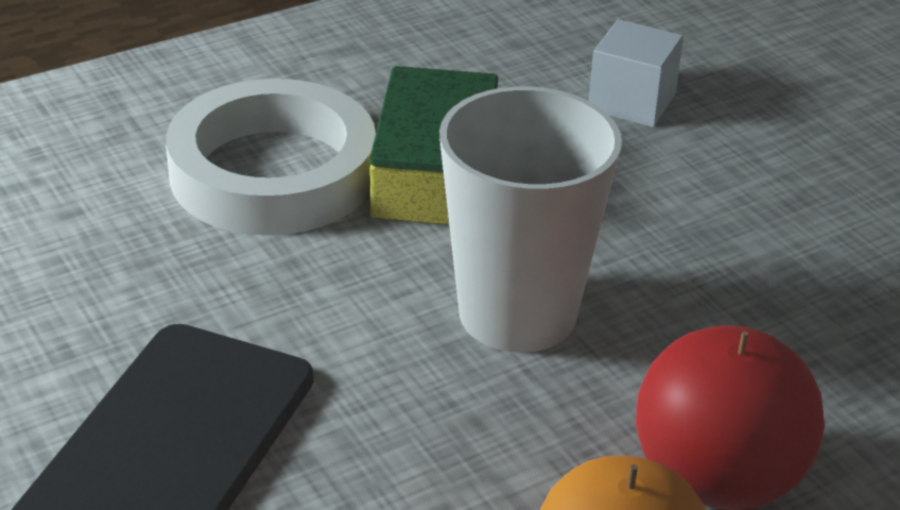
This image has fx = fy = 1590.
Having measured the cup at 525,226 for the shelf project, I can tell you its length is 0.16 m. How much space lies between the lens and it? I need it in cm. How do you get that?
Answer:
Actual span = 16.0 cm (from the question)
Endpoints: (477, 340), (543, 88)
Span in pixels = sqrt((543 - 477)^2 + (340 - 88)^2) = 260 px
Distance = focal length * actual span / span in pixels = 1590 * 16.0 / 260 = 97.8 cm
